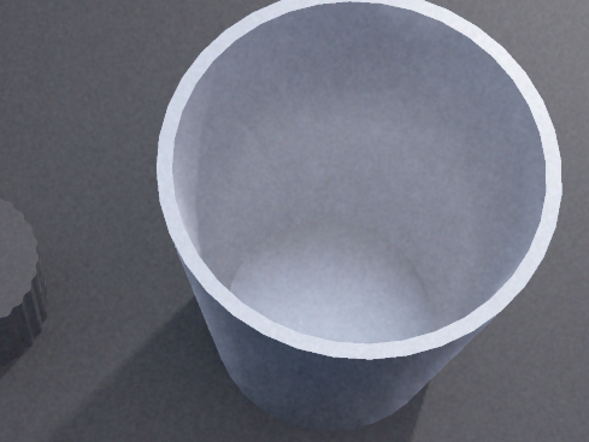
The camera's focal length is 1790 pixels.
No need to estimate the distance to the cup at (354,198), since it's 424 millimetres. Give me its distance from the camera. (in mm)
424
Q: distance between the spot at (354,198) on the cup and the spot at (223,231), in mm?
37
